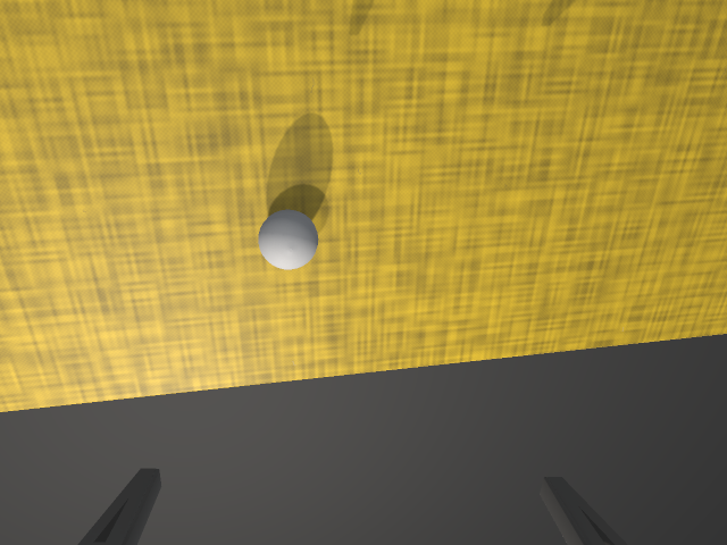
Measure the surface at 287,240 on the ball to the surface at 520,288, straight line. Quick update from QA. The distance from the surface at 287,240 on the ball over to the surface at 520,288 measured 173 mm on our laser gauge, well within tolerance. 173 mm
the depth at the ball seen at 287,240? 236 mm
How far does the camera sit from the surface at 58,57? 207 mm
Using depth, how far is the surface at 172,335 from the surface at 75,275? 66 mm
